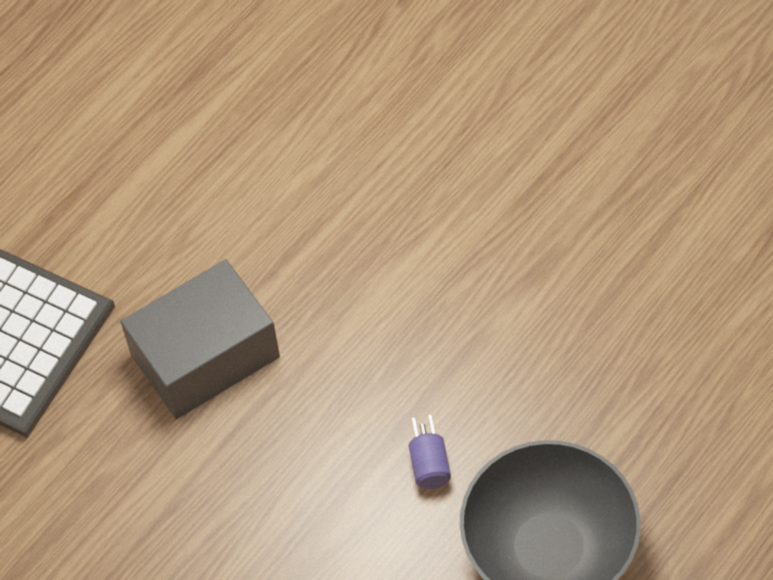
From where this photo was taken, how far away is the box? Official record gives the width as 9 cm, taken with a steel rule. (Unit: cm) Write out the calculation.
Physical size ≈ 9.0 cm (your figure)
Opposite edges: (143, 373), (258, 303)
Size in the image = √((258 - 143)² + (373 - 303)²) = 135 px
Focal length ≈ 2220 px
Distance from the camera = focal length × physical size / size in the image = 2220 × 9.0 / 135 = 148.0 cm
